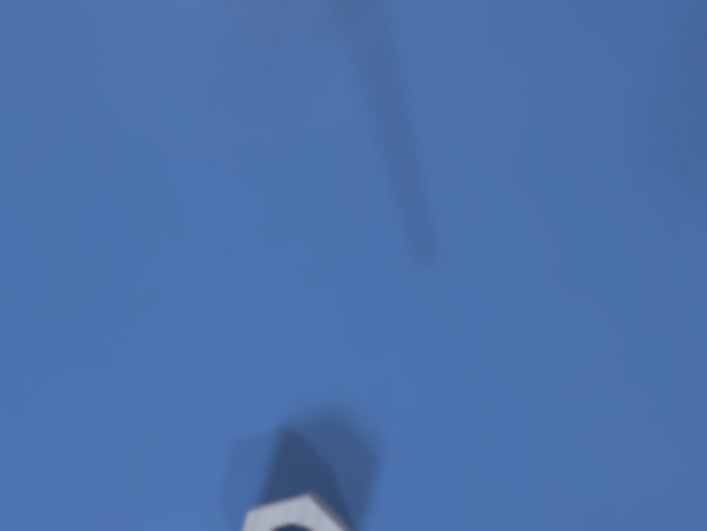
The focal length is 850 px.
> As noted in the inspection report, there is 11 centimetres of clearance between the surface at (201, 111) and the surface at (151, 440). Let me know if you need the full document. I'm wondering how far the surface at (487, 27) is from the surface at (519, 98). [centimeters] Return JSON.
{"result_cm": 2.6}
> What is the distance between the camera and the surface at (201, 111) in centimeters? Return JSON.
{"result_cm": 28.3}
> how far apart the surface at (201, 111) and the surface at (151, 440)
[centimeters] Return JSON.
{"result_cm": 11}
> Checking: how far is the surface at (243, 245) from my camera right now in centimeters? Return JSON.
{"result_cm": 27.4}
